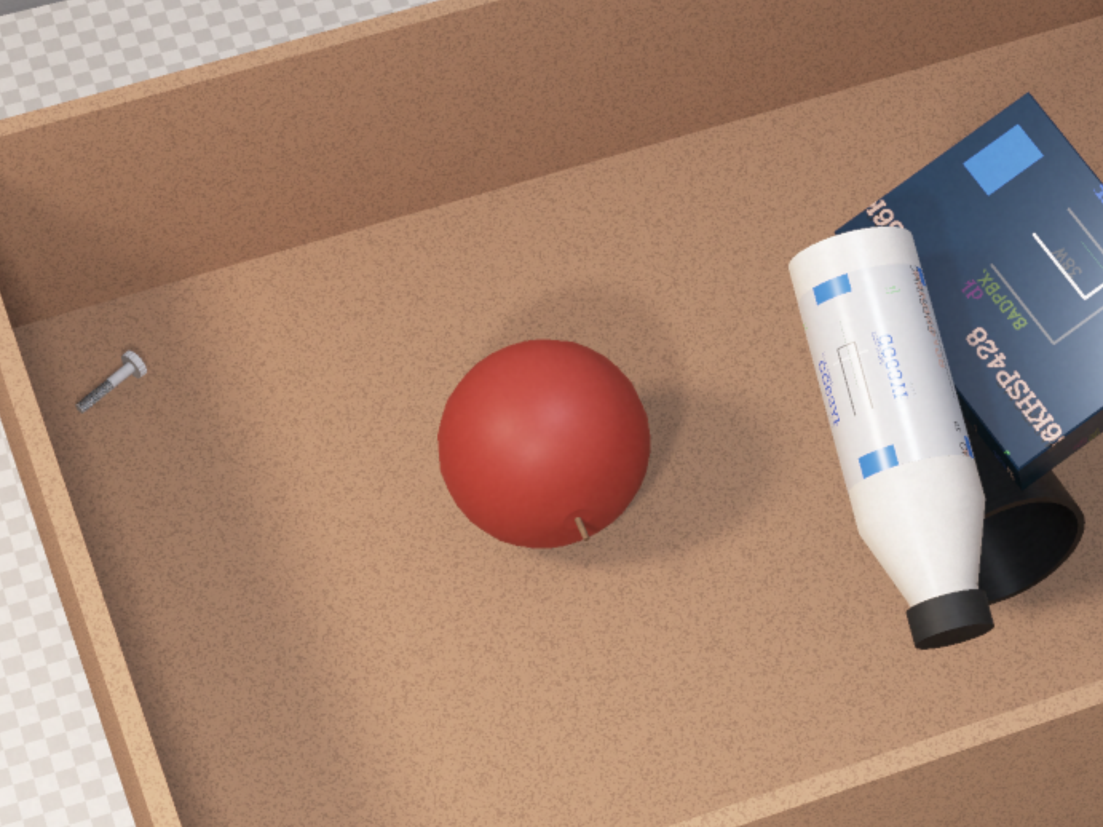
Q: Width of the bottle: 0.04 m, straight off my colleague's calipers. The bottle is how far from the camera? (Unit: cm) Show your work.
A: Actual size = 4.0 cm, as given
Opposite edges: (838, 455), (963, 422)
Apparent size = √((963 - 838)² + (455 - 422)²) = 129 px
Focal length ≈ 3570 px
Distance = focal length · actual size / apparent size = 3570 · 4.0 / 129 = 110.7 cm
